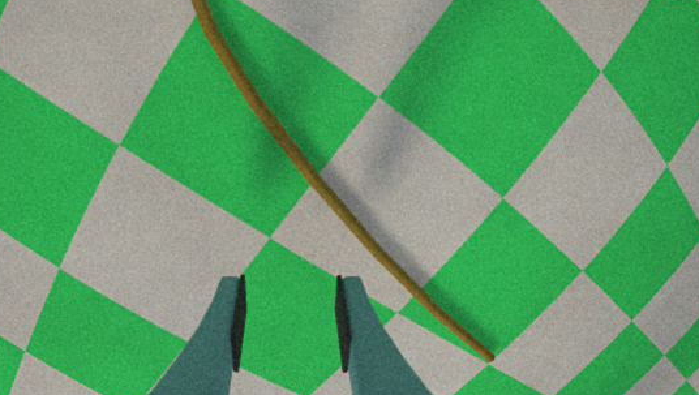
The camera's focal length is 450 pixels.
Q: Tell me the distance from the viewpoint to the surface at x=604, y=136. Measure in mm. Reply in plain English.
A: The z-distance from the camera to the surface at x=604, y=136 is 124 mm.
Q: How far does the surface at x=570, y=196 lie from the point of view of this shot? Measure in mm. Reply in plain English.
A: The camera depth at the surface at x=570, y=196 is 130 mm.
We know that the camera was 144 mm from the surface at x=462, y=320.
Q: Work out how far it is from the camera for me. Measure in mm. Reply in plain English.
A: The range from the camera to the surface at x=462, y=320 is 144 mm.
